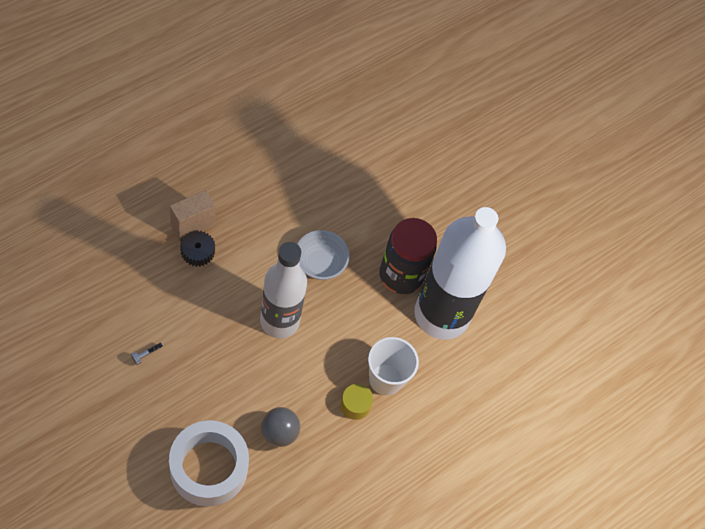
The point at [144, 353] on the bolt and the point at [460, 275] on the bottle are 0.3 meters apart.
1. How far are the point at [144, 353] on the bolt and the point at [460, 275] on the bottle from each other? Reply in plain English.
Using the given value, 0.3 meters.
